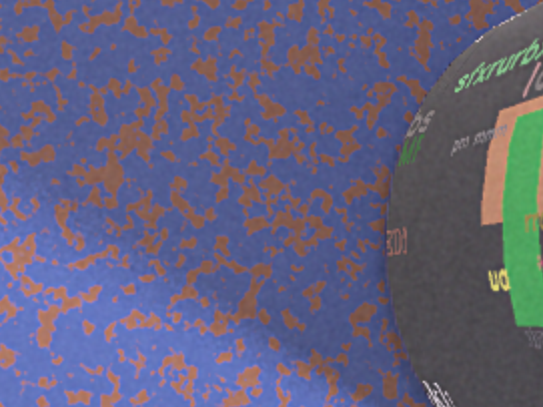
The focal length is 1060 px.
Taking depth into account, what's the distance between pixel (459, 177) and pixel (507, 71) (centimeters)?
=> about 1.3 cm
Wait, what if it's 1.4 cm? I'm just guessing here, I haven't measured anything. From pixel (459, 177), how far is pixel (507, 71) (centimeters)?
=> about 1.3 cm
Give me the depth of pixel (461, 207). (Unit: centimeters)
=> about 12.5 cm
